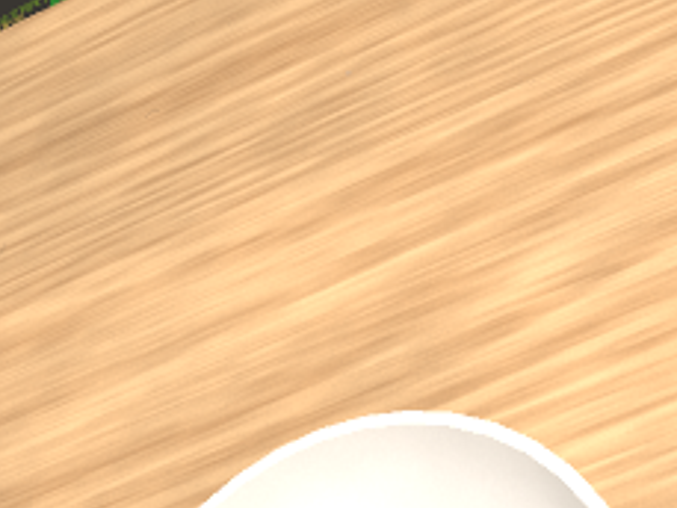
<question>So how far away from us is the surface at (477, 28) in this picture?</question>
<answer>Seen from the camera, the surface at (477, 28) lies at a depth of 357 mm.</answer>
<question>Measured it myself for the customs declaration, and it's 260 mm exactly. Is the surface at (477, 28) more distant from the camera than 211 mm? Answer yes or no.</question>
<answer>yes</answer>
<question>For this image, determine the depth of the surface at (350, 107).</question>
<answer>The camera is separated from the surface at (350, 107) by 264 mm.</answer>
